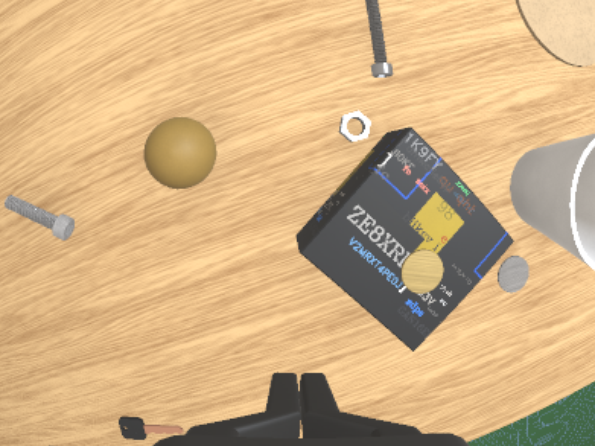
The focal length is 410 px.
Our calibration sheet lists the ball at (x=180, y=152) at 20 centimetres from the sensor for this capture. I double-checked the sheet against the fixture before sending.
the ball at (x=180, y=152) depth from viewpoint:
20 centimetres
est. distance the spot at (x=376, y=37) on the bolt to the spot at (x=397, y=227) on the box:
11.5 centimetres
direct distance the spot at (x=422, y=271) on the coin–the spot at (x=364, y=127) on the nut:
9 centimetres
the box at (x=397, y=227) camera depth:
20.2 centimetres
